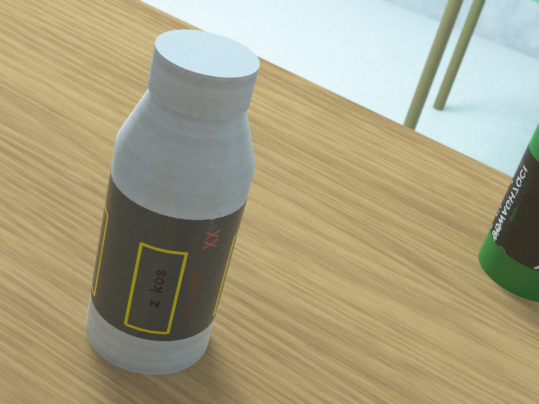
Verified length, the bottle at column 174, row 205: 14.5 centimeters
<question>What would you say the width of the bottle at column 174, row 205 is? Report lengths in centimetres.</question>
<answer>5.4 centimeters</answer>
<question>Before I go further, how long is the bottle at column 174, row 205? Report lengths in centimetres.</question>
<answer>14.5 centimeters</answer>
